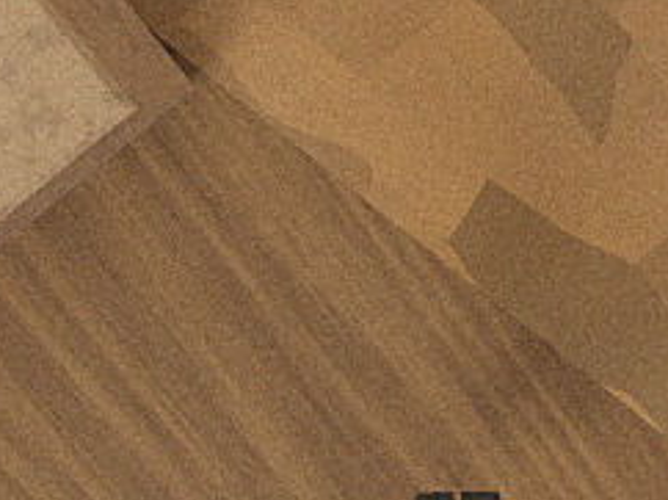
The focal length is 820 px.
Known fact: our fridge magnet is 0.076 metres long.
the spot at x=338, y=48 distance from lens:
0.107 metres
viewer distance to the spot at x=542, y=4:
0.103 metres
